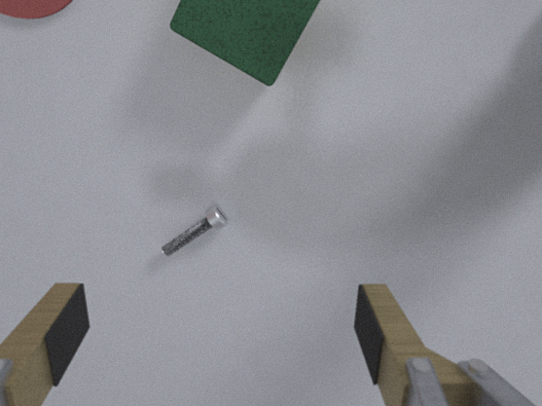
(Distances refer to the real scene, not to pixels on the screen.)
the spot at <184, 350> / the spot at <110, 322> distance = 7 cm
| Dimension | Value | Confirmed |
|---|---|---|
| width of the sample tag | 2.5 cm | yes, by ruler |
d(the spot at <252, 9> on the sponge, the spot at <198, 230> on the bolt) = 17 cm
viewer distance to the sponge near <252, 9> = 26 cm
